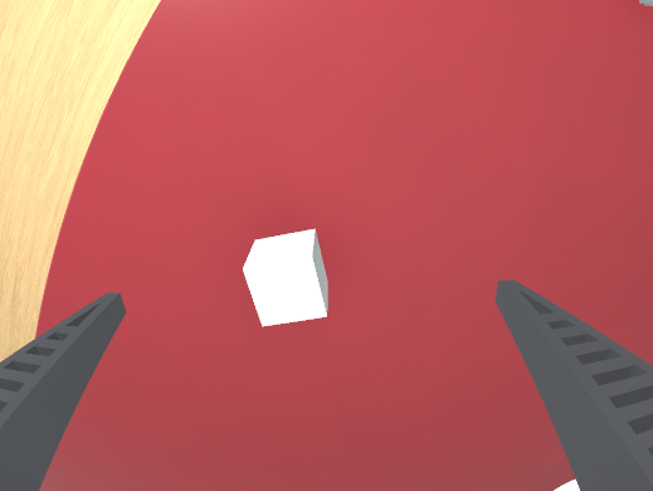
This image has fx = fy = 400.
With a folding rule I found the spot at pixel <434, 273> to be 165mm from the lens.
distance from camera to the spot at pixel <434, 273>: 165mm
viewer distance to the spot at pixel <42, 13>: 608mm
